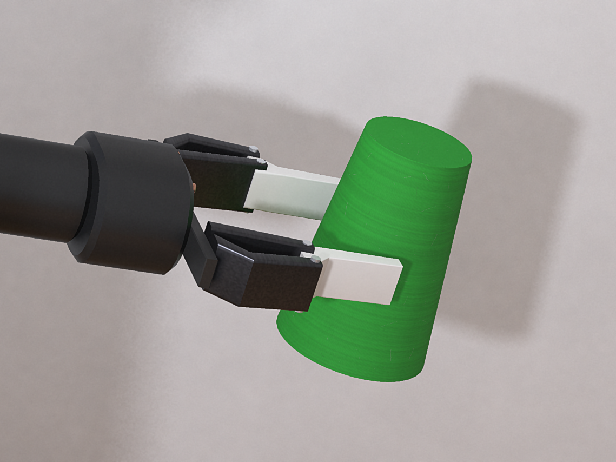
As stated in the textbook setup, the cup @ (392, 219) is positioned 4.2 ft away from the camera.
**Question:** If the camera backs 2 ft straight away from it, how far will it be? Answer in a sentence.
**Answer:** Going by the figure you gave, it's 6.2 ft.

